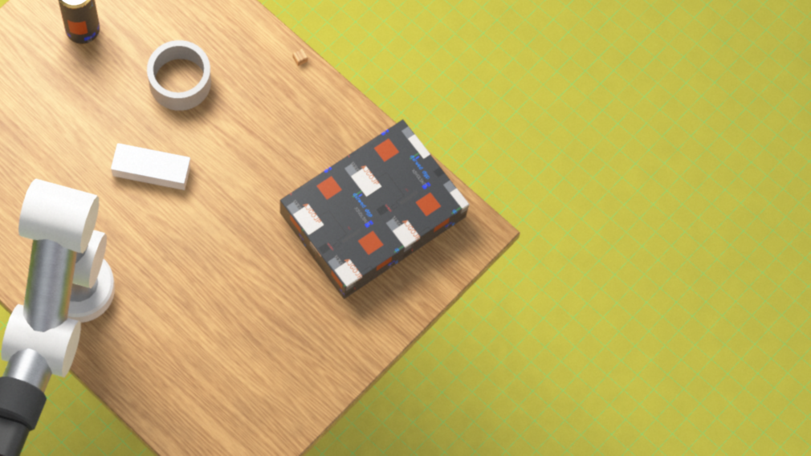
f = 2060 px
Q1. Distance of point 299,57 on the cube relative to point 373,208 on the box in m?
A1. about 0.28m

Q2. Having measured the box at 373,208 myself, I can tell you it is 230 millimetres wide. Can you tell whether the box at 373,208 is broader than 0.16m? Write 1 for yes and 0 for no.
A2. 1

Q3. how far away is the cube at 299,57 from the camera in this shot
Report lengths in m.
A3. about 3.12m

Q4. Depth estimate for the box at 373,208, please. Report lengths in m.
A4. about 2.99m

